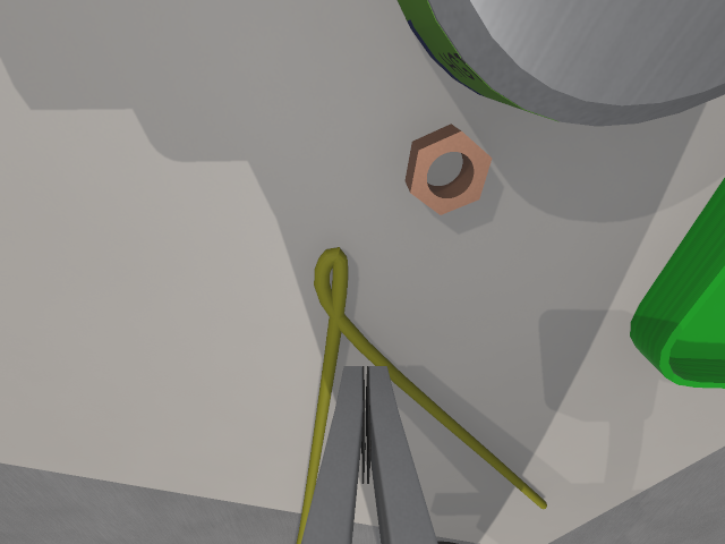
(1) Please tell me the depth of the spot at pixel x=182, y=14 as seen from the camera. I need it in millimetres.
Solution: approximately 77 millimeters
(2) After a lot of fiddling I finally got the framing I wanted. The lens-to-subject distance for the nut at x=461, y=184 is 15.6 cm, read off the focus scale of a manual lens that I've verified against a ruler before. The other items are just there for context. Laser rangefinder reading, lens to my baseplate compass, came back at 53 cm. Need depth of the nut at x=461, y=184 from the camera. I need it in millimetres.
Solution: 156 millimeters
